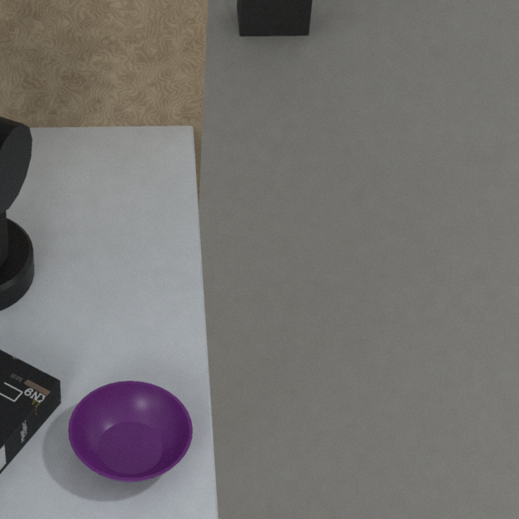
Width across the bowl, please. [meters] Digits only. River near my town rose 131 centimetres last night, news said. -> 0.11
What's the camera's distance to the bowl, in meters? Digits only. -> 1.53
